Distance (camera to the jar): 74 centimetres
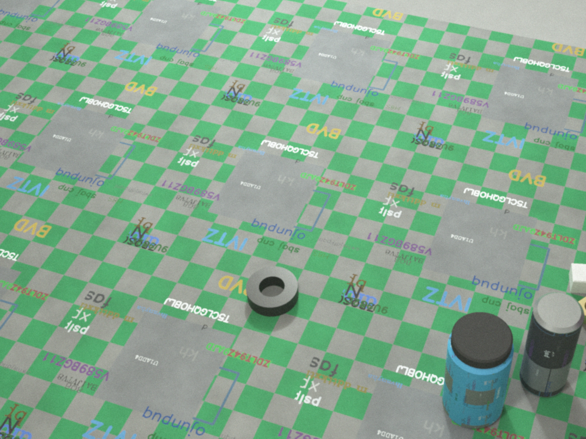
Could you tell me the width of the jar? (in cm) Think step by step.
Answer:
Depth ~ 74.0 cm (your figure)
Opposite edges: (445, 366), (509, 374)
Size in the image = sqrt((509 - 445)**2 + (374 - 366)**2) = 64 px
Focal length ~ 920 px
Actual size = depth * size in the image / focal length = 74.0 * 64 / 920 = 5.1 cm
